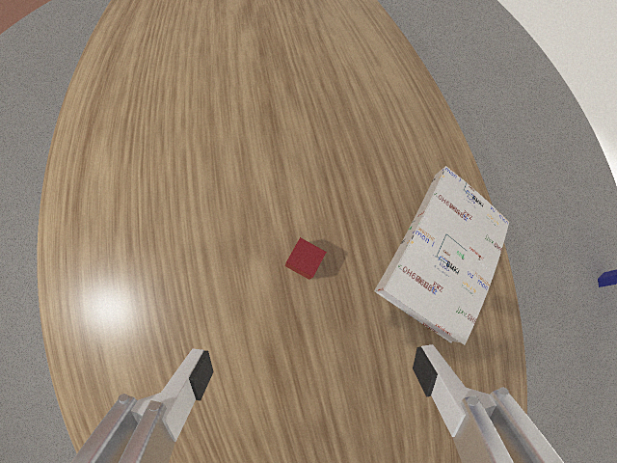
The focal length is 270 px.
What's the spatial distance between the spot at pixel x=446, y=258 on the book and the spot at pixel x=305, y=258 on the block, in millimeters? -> 164 mm
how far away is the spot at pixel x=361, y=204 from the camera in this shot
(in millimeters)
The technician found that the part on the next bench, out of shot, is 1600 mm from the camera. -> 318 mm
